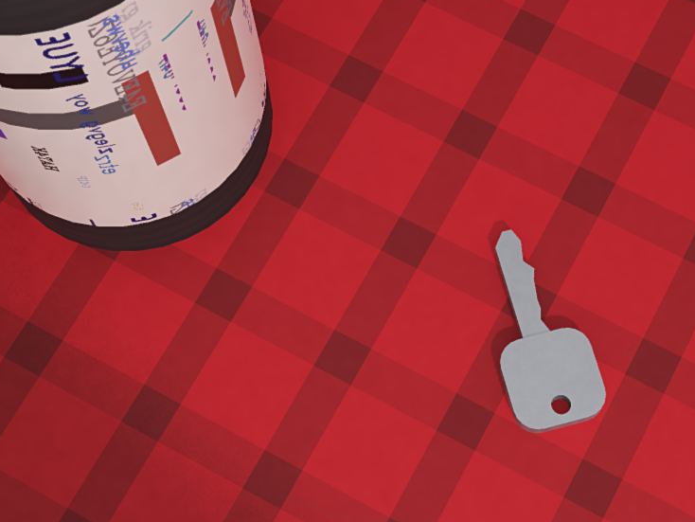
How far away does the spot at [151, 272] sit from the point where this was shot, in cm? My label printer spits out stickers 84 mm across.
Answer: 29.6 centimeters
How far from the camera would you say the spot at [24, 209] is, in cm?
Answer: 30.2 centimeters
